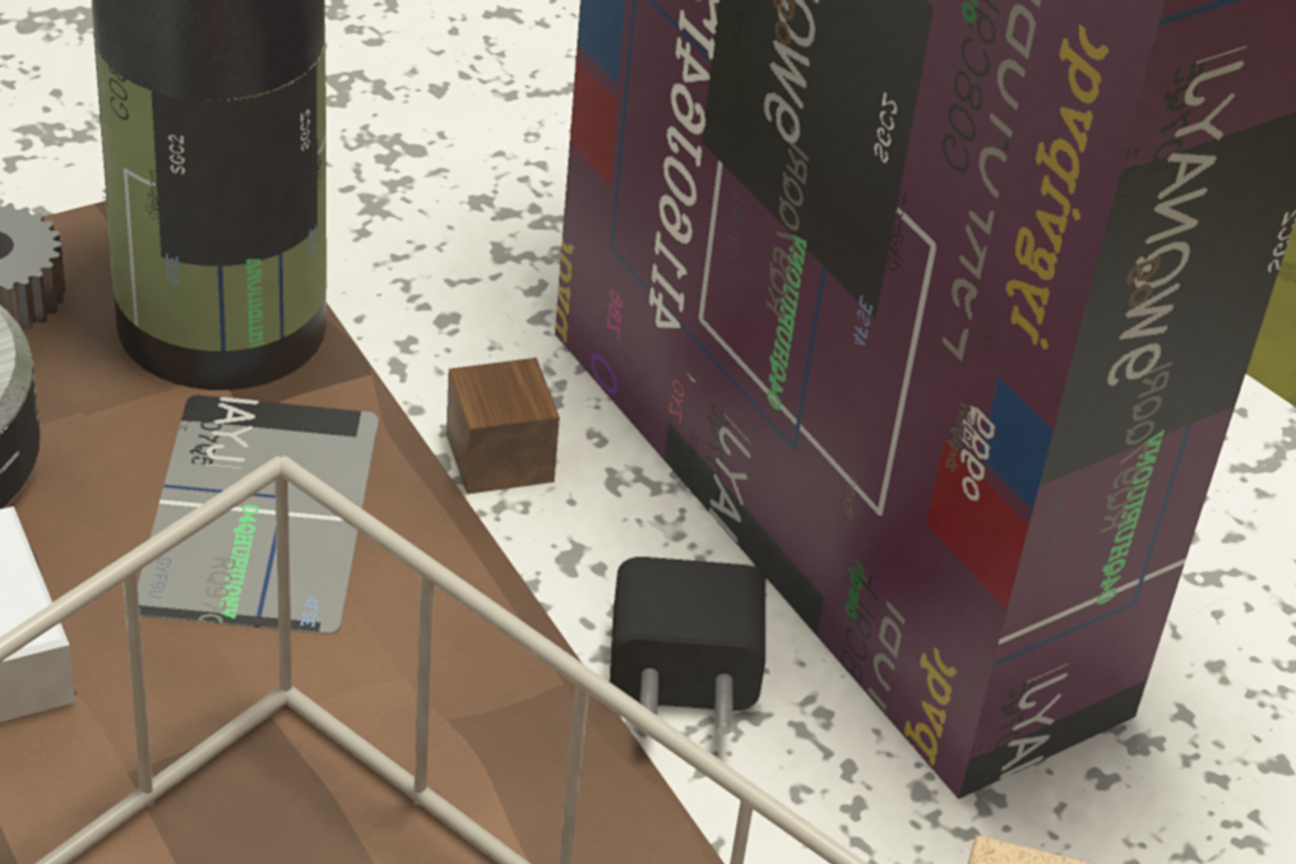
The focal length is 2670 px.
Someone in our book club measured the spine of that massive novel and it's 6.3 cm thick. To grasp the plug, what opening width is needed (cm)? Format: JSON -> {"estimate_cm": 3.9}
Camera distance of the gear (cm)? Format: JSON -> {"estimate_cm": 76.1}
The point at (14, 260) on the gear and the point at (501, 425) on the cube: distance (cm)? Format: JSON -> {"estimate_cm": 15.5}
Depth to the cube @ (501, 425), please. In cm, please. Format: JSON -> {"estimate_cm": 72.4}
